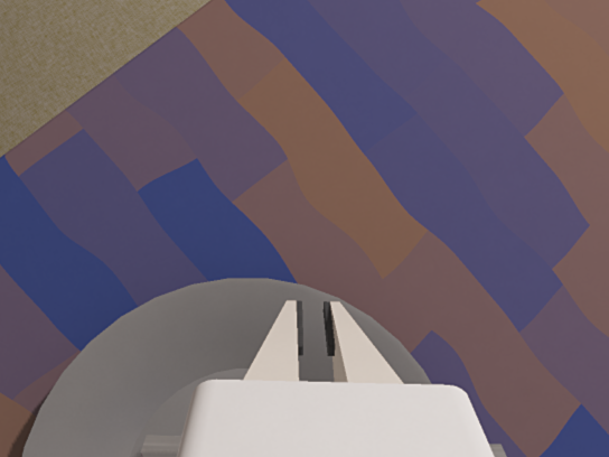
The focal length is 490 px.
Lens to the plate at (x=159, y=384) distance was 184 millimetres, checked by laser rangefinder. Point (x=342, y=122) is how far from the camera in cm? 21.2 centimetres
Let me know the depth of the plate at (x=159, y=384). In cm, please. 18.4 centimetres
